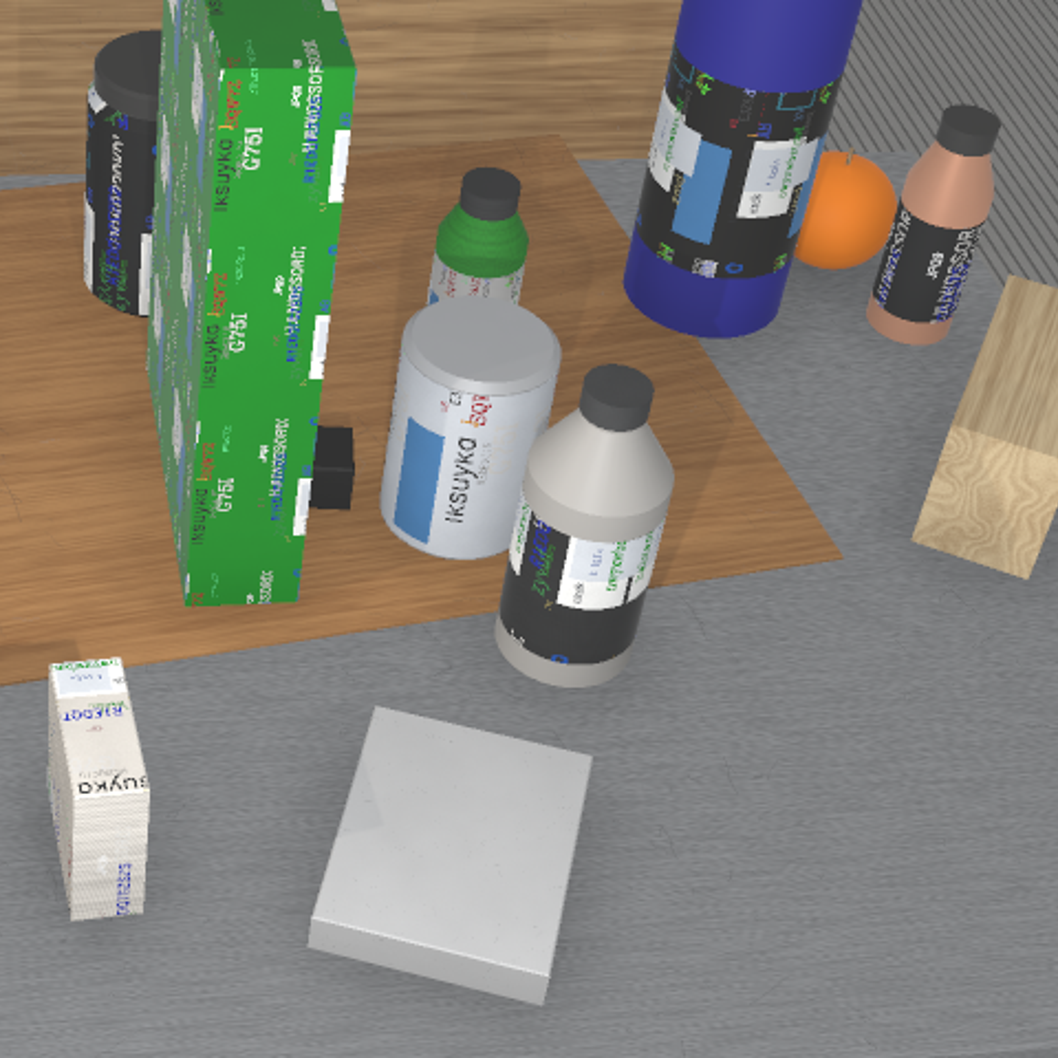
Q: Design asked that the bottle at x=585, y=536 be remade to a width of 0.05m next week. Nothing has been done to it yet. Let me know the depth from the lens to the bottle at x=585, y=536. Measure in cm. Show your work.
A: True span ≈ 6.2 cm
Edge pixels: (518, 509), (657, 541)
Span in the image = sqrt((657 - 518)^2 + (541 - 509)^2) = 143 px
Focal length ≈ 2320 px
Depth = focal length * true span / span in the image = 2320 * 6.2 / 143 = 100.6 cm
